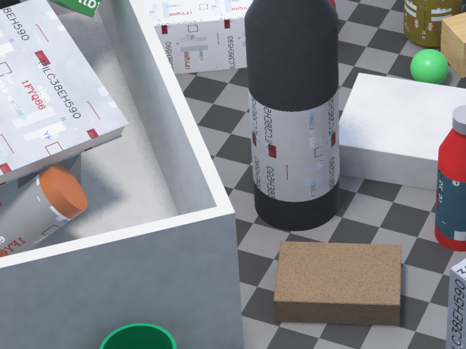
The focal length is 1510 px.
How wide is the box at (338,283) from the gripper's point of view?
approx. 0.12 m
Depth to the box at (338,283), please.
approx. 1.43 m
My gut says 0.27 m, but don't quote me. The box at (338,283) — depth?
approx. 1.43 m
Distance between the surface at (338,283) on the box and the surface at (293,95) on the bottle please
approx. 0.18 m
